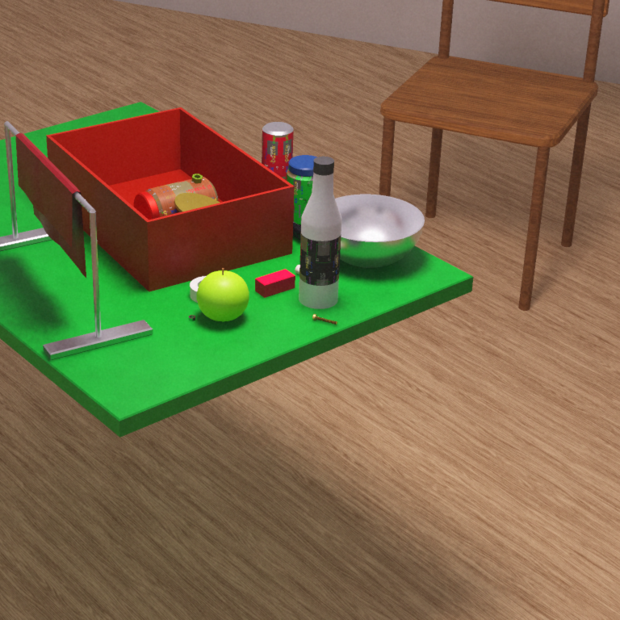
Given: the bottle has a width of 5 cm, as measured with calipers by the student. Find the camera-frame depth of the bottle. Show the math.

Real span = 5.0 cm, as given
Edges: (301, 232), (341, 233)
Apparent span = √((341 − 301)² + (233 − 232)²) = 40 px
Focal length ≈ 1450 px
Depth = focal length × real span / apparent span = 1450 × 5.0 / 40 = 181.2 cm
